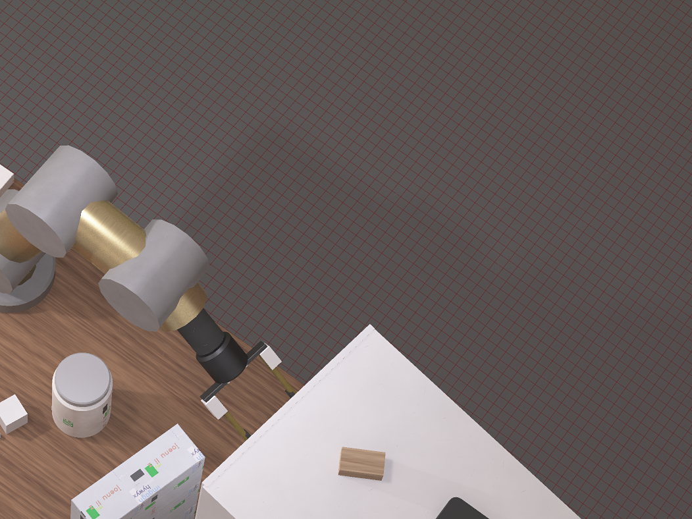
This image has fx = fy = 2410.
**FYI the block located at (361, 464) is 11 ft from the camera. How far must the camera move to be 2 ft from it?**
9 ft.

